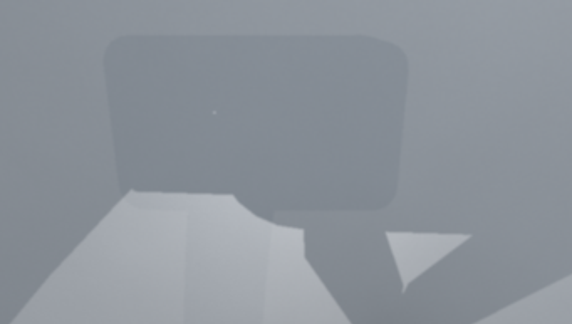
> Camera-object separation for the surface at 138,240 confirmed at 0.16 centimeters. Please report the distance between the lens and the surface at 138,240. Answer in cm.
I think there's been a mix-up: it looks like 13.4 centimeters, not 0.16 centimeters.
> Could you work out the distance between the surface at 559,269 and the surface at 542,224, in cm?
1.3 centimeters
